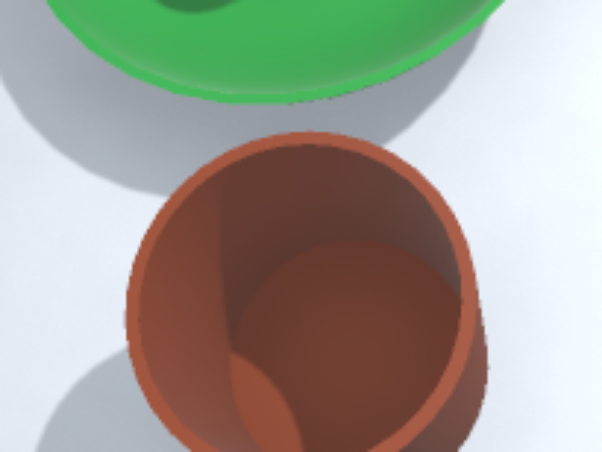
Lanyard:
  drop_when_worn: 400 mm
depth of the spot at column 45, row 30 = 345 mm.
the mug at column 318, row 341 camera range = 294 mm.
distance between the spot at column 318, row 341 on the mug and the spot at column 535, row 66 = 103 mm.
